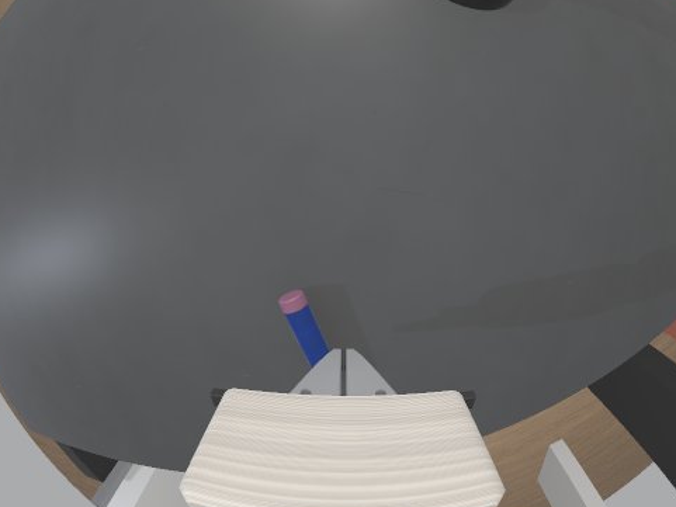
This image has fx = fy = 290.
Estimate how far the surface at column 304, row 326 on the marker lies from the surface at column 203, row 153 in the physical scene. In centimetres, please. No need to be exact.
That's roughly 13 cm.

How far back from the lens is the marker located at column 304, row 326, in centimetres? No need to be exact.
I'd say 17 cm.

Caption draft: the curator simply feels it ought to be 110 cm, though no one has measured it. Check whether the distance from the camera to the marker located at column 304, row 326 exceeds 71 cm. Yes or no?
no

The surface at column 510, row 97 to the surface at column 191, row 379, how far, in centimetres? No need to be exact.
It comes to 33 cm.

